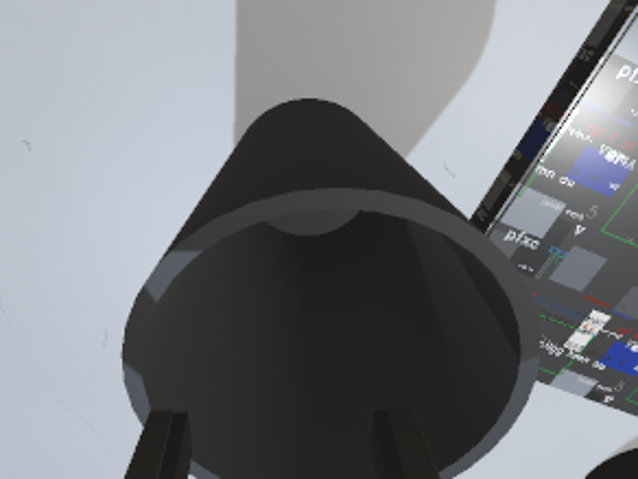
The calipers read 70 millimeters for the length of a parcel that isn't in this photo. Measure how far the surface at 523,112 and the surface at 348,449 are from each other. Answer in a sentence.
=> Taking depth into account, the surface at 523,112 and the surface at 348,449 are 109 millimeters apart.
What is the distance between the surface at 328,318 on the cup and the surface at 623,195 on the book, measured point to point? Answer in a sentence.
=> As the crow flies, the surface at 328,318 on the cup to the surface at 623,195 on the book is 94 millimeters.
